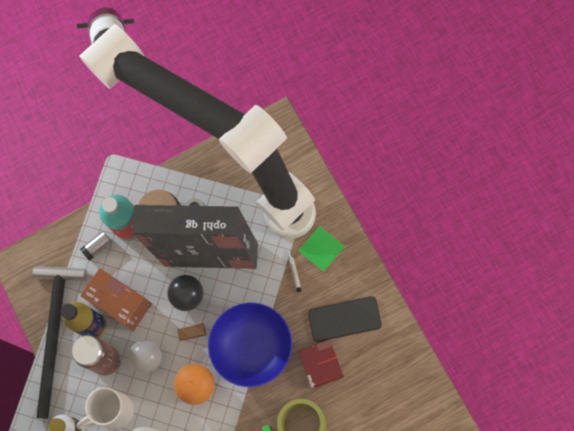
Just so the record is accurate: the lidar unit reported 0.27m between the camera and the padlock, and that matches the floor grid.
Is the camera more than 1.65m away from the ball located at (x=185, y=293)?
Yes
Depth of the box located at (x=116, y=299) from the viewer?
About 2.23m
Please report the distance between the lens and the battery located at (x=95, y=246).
About 2.3m
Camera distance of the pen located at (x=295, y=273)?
About 2.27m
